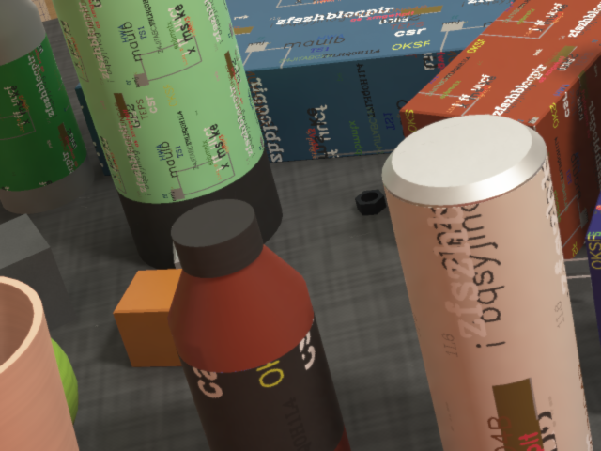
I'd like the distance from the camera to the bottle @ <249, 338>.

482 mm.

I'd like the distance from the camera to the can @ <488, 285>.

442 mm.

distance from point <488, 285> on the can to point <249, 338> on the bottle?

89 mm.

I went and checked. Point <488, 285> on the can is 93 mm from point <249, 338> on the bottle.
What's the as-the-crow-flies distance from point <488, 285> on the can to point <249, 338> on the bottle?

93 mm.

